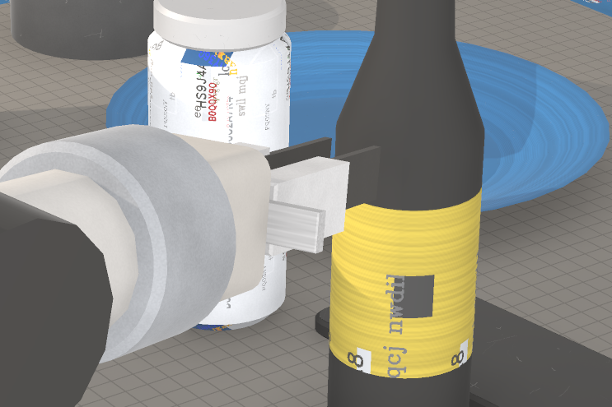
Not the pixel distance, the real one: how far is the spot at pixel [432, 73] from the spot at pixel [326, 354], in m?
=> 0.19 m
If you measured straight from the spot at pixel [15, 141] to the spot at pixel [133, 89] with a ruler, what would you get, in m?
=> 0.07 m
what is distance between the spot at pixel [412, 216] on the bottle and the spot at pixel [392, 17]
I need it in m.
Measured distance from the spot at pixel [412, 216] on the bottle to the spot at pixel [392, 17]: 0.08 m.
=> 0.08 m
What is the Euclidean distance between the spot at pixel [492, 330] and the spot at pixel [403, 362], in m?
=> 0.12 m
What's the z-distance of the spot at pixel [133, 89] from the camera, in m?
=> 1.32 m
